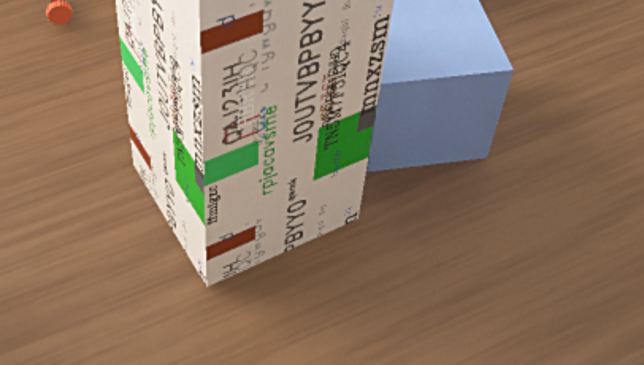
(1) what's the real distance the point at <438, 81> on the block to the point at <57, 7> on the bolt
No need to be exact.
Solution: approx 0.19 m
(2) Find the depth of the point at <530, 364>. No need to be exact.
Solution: That's 0.36 m.
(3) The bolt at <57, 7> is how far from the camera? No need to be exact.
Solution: It's 0.44 m away.
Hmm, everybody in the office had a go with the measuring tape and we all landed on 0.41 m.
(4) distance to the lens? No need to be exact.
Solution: 0.41 m from the camera.
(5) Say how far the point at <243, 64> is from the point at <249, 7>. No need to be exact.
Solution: I get 0.02 m.
